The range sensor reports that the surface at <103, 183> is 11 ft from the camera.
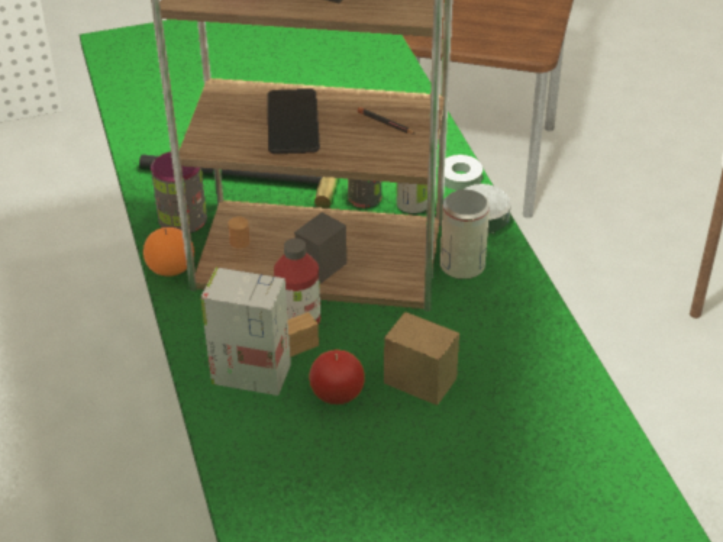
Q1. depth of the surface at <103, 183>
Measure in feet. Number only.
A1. 11

